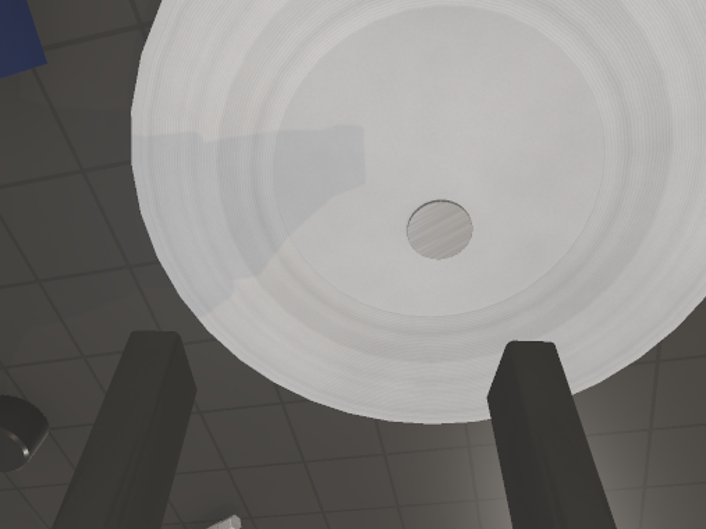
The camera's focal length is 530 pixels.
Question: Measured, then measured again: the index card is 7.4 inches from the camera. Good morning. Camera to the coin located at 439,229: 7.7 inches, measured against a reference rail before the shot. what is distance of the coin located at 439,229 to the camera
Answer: 7.7 inches

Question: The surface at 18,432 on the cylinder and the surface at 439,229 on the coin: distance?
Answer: 8.7 inches

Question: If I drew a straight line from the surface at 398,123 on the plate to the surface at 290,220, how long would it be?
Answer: 2.1 inches

